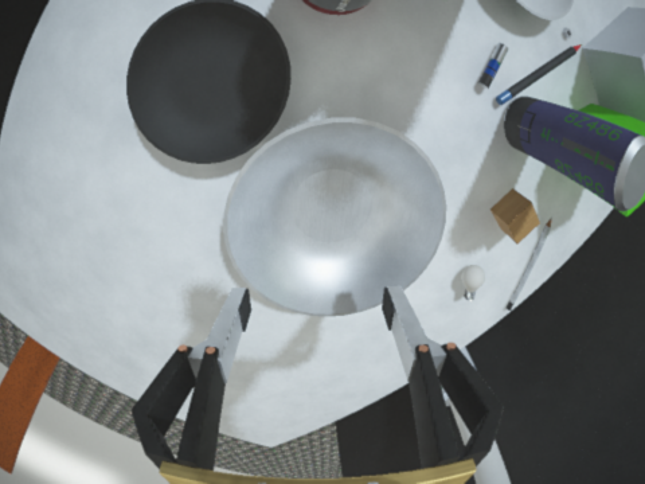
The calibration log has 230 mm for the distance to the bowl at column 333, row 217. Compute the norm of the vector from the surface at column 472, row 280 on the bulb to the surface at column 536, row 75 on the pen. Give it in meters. 0.198 meters
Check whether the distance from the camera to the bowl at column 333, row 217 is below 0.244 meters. yes
